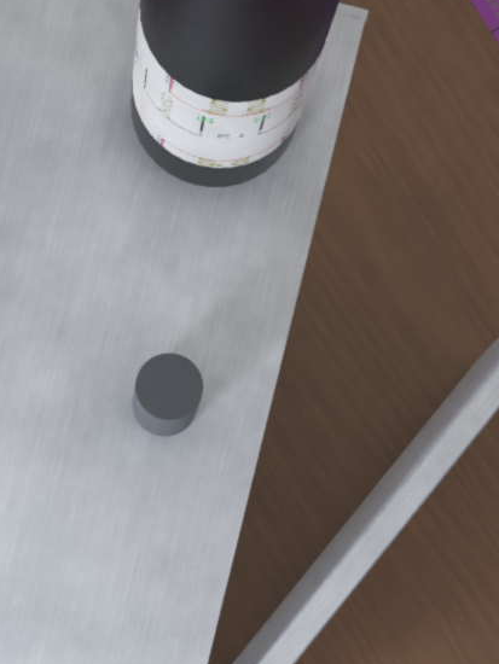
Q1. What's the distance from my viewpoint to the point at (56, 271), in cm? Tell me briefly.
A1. Close to 124.4 centimetres.

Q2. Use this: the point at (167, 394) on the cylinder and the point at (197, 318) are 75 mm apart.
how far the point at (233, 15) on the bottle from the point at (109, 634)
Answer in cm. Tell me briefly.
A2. Straight line: 34.9 centimetres.

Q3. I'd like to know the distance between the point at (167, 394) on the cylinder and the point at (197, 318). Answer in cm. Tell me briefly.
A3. You said it's 7.5 centimetres.

